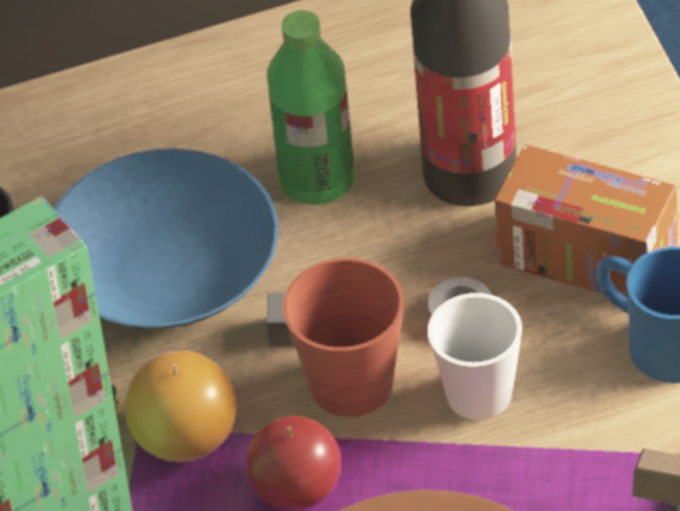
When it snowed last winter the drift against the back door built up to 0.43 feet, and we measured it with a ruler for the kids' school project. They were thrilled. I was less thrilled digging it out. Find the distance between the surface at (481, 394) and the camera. 11 feet
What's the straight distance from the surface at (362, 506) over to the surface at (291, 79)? 1 foot
